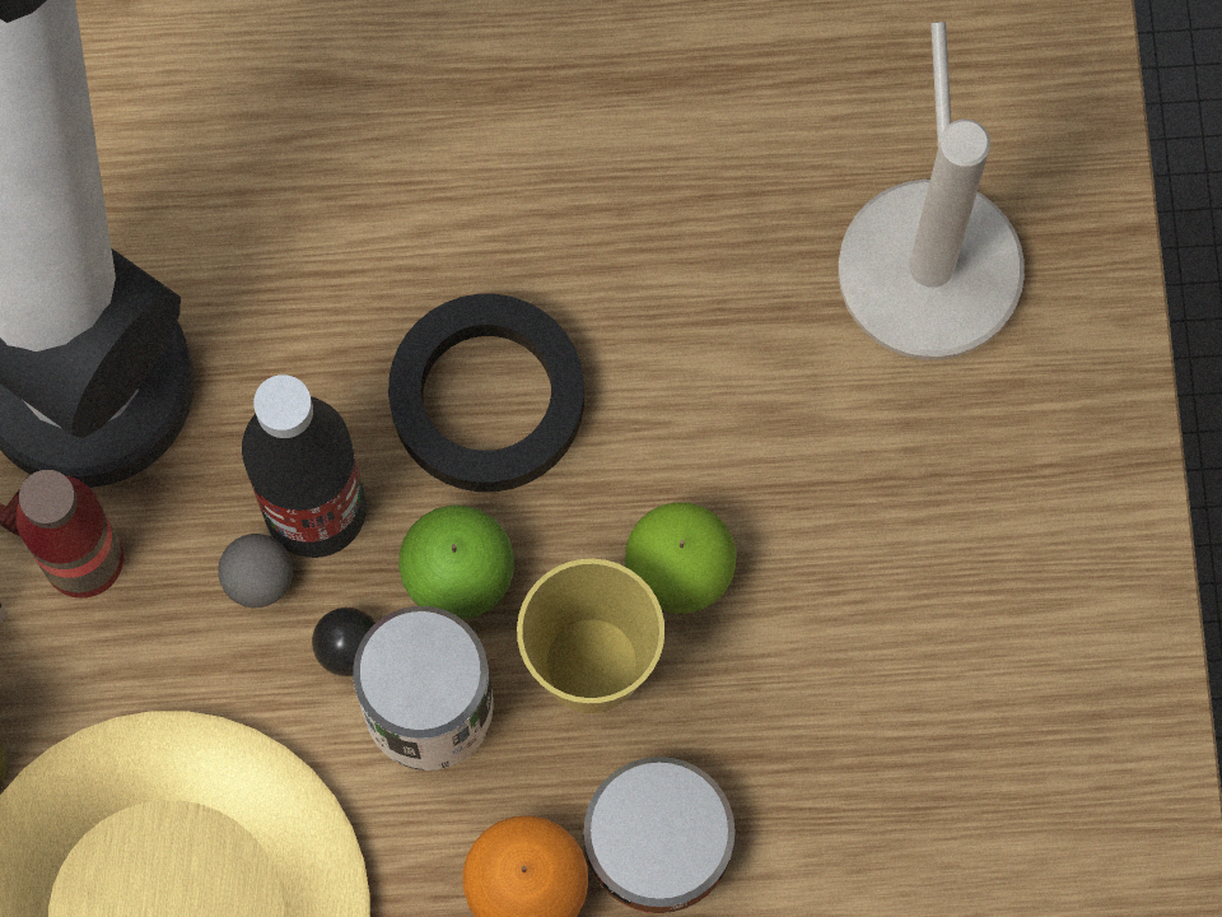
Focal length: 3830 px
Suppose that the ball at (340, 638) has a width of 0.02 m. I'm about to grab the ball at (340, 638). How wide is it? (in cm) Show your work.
Physical size ≈ 2.0 cm (from the question)
There's nothing to calculate: the width is 2.0 cm.
